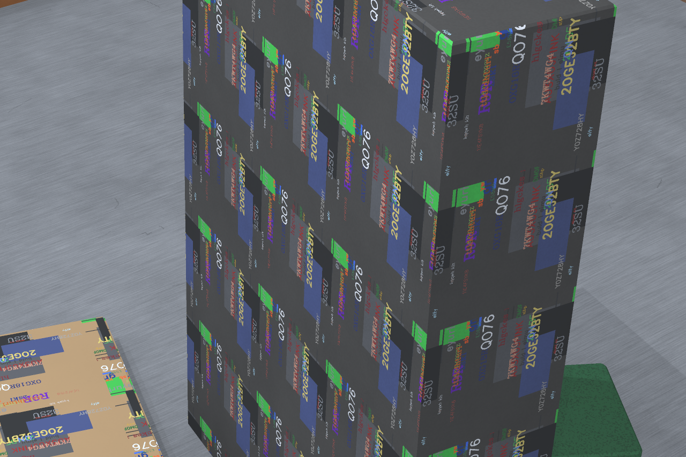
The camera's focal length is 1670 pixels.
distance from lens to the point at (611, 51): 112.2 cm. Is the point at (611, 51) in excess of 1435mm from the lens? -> No.
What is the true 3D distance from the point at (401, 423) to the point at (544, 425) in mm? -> 58
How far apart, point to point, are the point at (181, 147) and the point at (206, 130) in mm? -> 322
